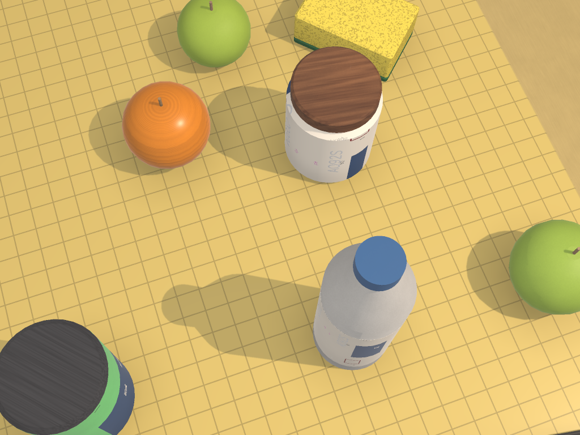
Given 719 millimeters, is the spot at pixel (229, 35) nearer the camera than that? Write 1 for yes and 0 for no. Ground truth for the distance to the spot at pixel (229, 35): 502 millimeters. 1
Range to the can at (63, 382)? 373 millimeters
